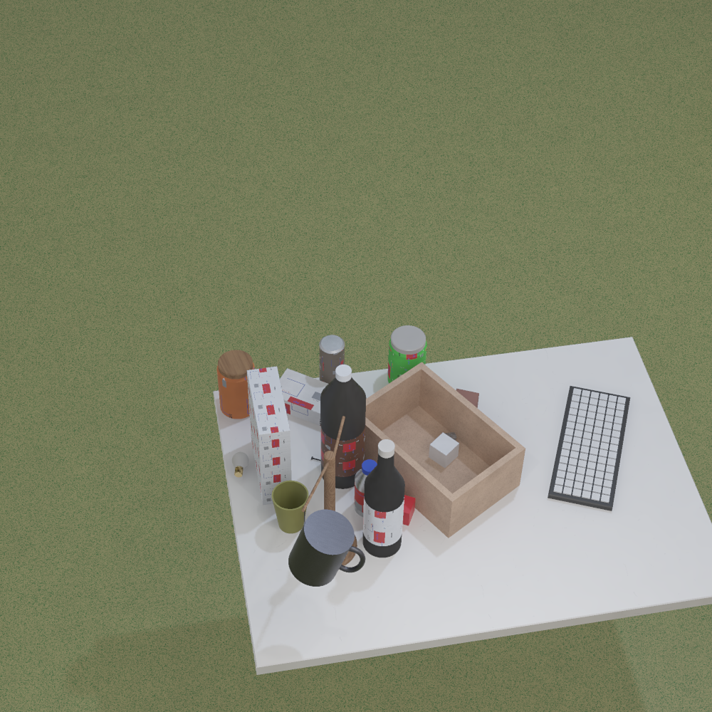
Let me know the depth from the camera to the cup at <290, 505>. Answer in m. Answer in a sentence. The depth of the cup at <290, 505> is 2.85 m.
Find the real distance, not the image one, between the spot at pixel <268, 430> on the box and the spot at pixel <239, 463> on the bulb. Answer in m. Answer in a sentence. In the real scene, the spot at pixel <268, 430> on the box and the spot at pixel <239, 463> on the bulb are separated by 0.22 m, point to point.
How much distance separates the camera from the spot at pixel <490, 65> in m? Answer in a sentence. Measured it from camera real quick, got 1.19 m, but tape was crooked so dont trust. Measured from the camera, the spot at pixel <490, 65> is 5.17 m away.
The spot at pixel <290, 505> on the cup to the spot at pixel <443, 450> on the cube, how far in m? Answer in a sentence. The 3D distance between the spot at pixel <290, 505> on the cup and the spot at pixel <443, 450> on the cube comes to 0.33 m.
